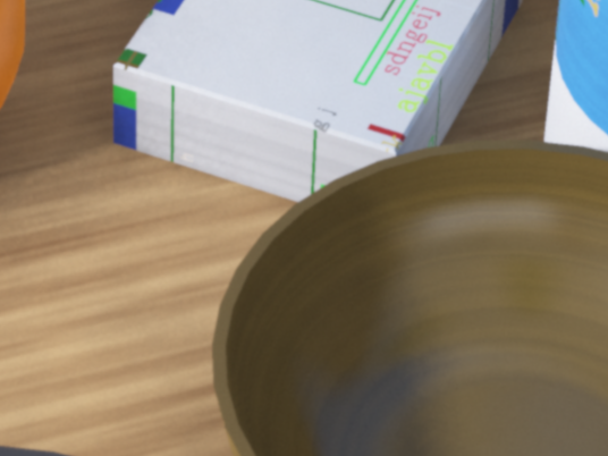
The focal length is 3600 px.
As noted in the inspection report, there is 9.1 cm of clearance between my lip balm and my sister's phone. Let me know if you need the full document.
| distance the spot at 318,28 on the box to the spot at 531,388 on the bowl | 11 cm |
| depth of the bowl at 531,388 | 83 cm |
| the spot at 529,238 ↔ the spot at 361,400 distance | 5.7 cm |
